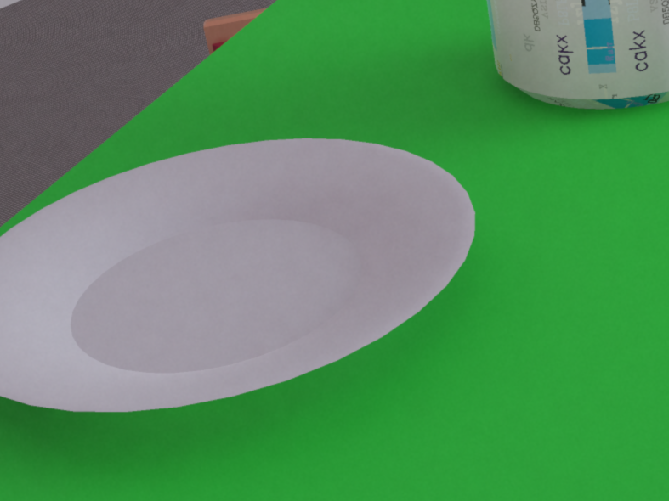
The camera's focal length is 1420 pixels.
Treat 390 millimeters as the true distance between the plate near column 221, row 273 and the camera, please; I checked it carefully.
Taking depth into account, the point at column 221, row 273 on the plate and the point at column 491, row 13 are 140 millimeters apart.
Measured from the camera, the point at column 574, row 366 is 327 millimeters away.
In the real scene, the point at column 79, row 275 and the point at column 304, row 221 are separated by 66 millimeters, point to point.
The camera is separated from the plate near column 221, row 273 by 390 millimeters.
